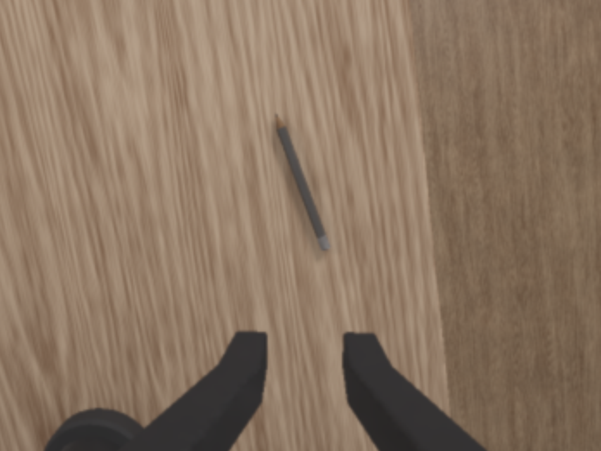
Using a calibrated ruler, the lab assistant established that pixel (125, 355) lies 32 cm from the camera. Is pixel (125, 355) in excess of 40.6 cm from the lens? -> No.
